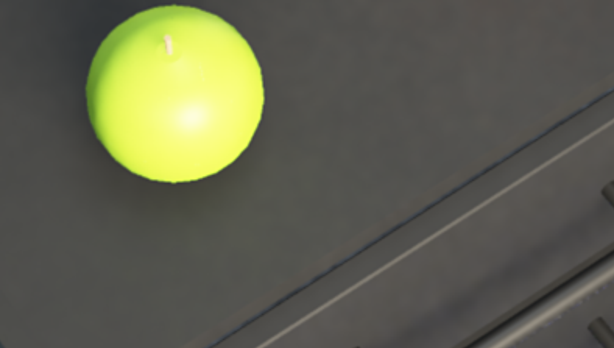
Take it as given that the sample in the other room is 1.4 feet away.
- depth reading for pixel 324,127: 4.2 feet.
